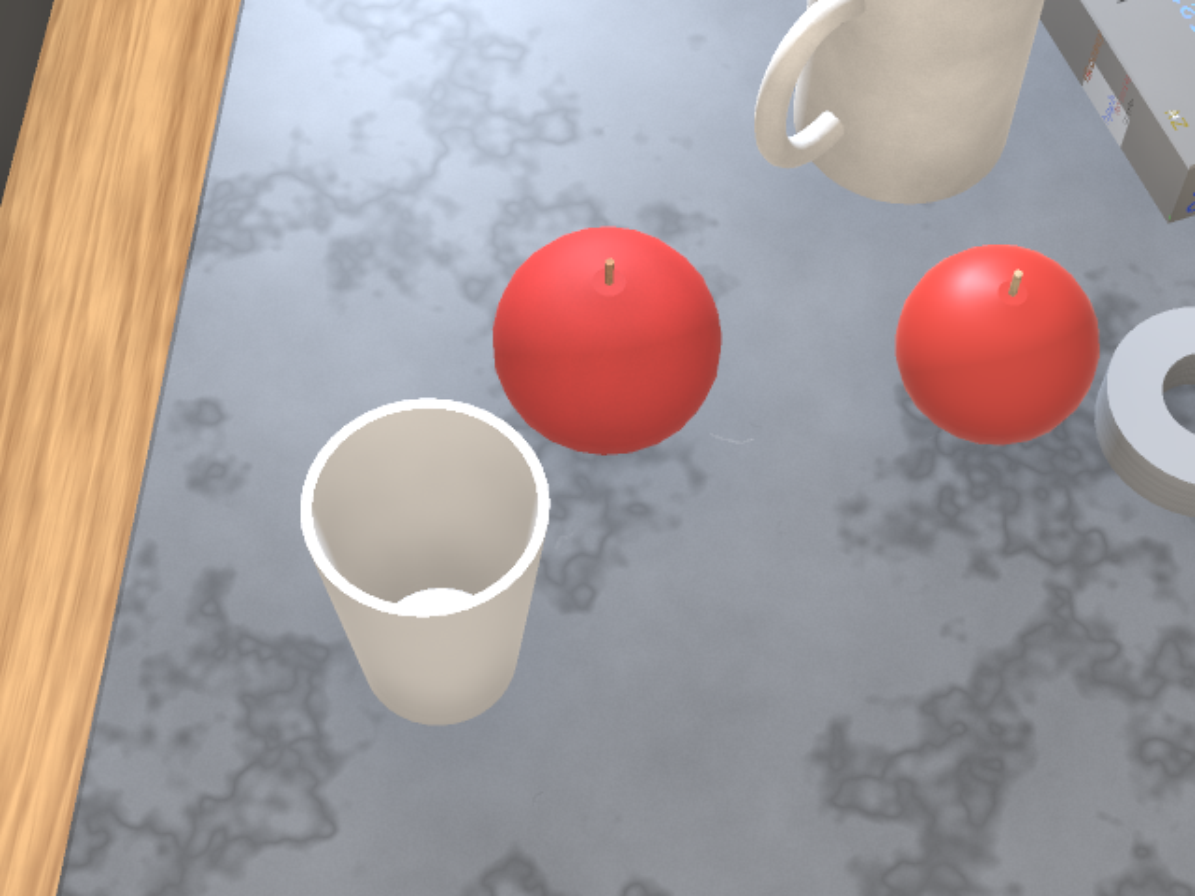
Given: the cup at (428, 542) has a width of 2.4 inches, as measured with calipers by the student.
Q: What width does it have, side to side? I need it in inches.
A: 2.4 inches.
